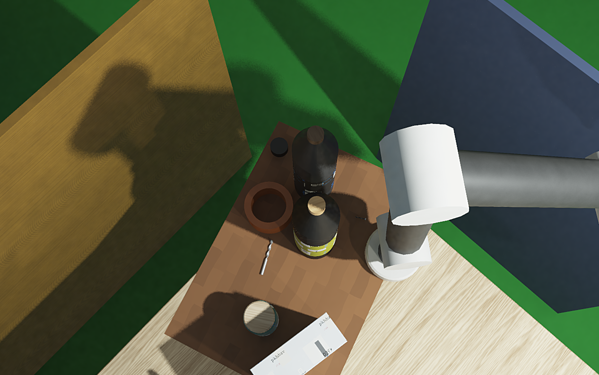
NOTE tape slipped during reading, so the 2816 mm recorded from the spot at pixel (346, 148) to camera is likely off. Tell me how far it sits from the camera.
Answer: 2302 mm.
